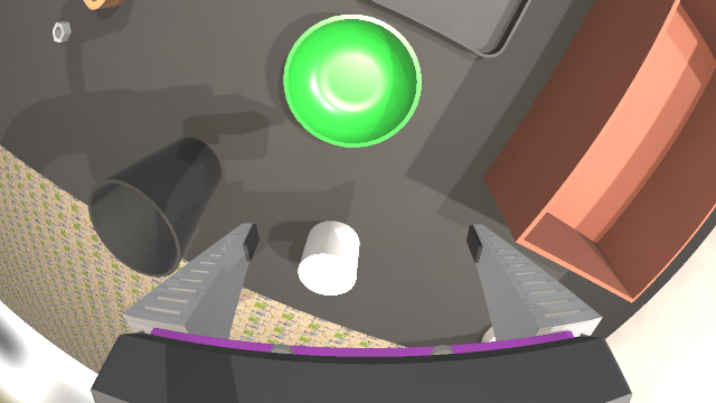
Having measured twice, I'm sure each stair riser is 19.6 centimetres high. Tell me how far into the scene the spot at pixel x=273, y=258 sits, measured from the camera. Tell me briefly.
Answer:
The camera is 32.8 centimetres from the spot at pixel x=273, y=258.
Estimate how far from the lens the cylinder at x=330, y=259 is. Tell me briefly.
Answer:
Roughly 26.1 centimetres.
